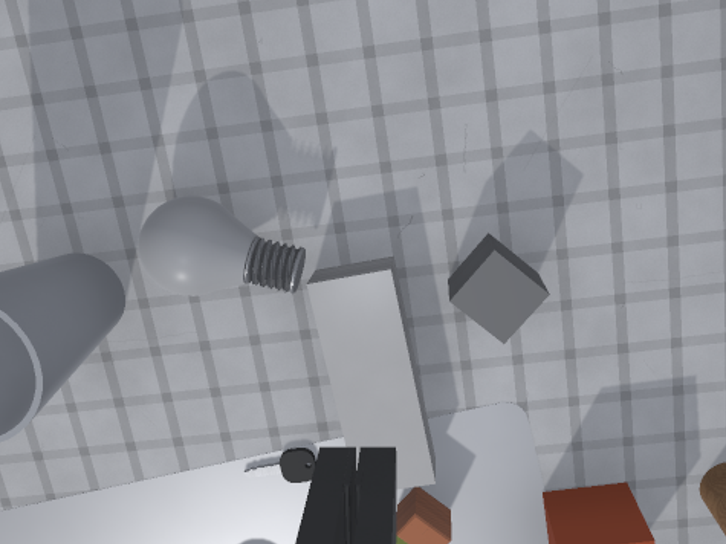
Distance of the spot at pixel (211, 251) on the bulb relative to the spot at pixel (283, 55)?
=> 4.3 in
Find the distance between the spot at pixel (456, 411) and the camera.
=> 15.2 in
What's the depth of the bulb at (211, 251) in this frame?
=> 12.7 in
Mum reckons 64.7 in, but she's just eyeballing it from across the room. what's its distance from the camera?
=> 12.7 in
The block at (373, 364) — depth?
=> 13.9 in
